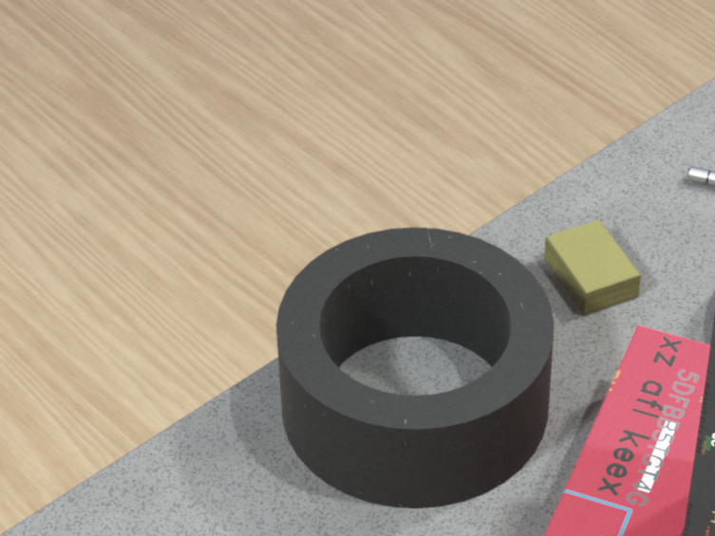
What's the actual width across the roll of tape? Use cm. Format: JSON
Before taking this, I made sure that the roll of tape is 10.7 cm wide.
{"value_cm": 10.7}

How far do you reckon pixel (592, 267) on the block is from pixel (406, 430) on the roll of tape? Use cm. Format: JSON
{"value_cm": 14.8}

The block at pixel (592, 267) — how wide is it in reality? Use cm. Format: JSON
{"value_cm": 2.9}

